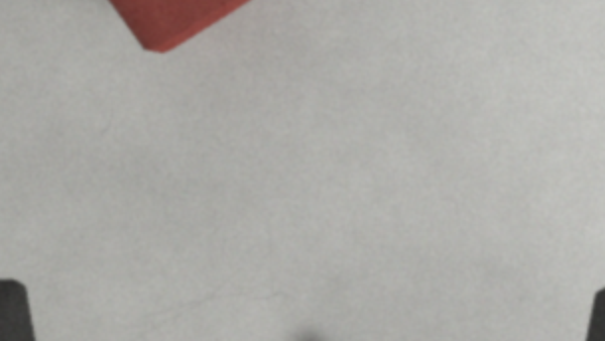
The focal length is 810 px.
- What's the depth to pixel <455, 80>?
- 0.206 m.
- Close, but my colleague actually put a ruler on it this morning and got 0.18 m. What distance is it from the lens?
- 0.18 m.
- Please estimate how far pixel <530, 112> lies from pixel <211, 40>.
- 0.073 m.
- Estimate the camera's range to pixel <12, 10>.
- 0.173 m.
